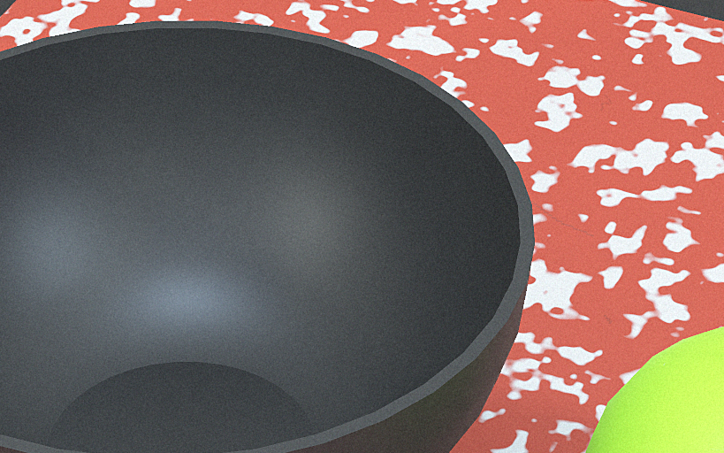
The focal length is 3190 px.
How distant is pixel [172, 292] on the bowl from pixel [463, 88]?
Around 4.7 inches
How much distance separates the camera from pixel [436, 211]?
Around 27.9 inches
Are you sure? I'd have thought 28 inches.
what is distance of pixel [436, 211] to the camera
Around 27.9 inches
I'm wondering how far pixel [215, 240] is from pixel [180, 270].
Around 0.4 inches
